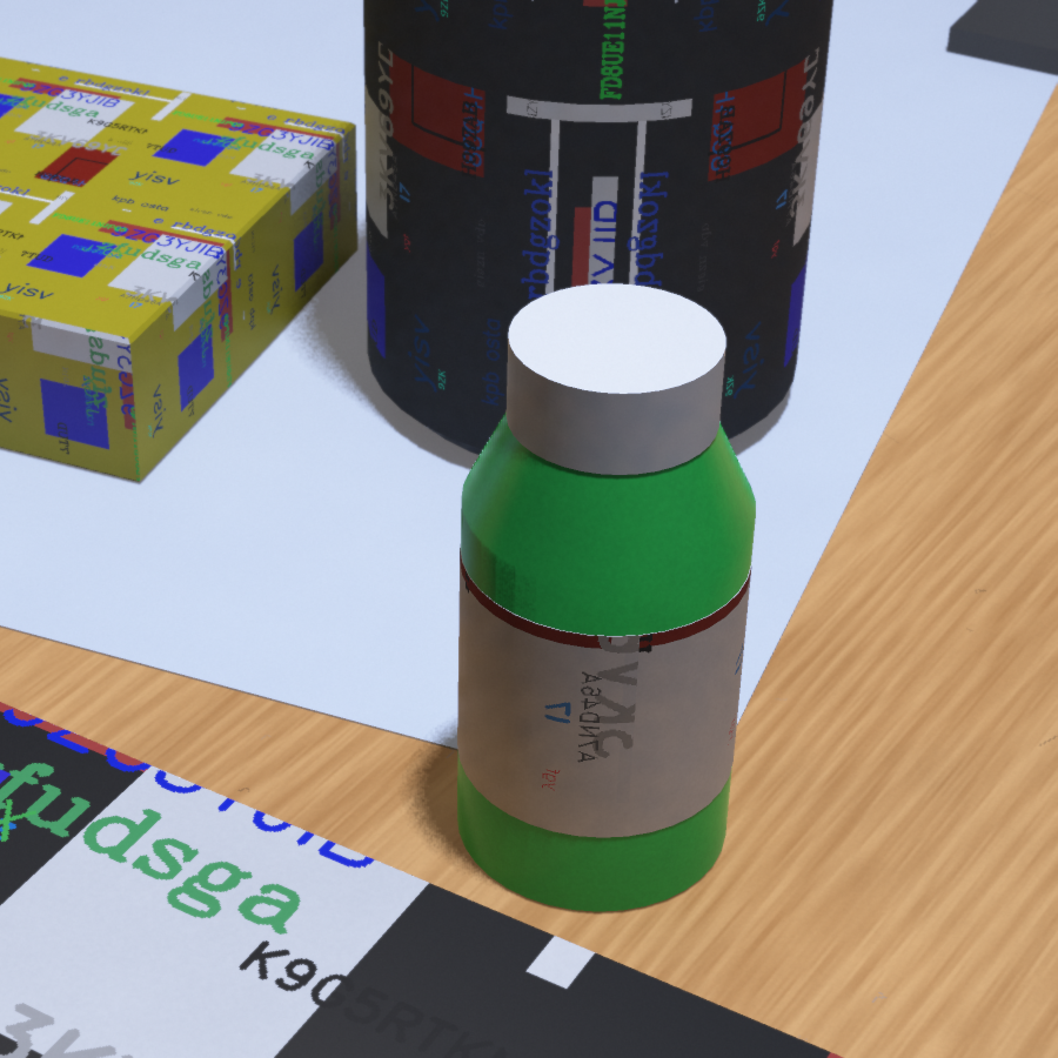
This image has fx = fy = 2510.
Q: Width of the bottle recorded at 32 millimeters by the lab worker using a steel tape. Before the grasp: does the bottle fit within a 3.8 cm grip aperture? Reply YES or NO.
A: YES
